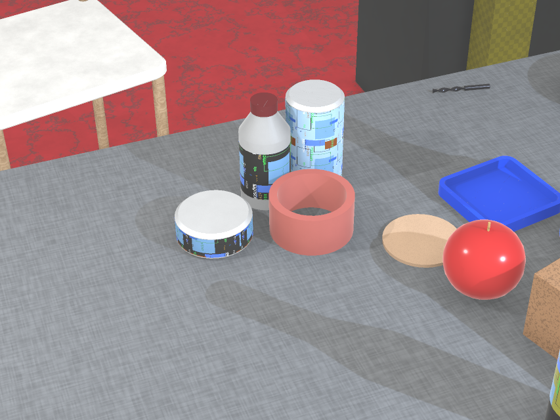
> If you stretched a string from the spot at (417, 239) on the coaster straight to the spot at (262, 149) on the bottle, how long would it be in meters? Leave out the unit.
0.2
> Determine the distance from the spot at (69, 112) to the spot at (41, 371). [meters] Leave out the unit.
2.09
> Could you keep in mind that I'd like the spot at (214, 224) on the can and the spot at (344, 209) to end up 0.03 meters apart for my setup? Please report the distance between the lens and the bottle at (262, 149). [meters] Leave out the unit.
1.14
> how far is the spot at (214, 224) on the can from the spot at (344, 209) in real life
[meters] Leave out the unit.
0.14
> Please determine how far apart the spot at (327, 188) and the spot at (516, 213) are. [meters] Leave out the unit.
0.22
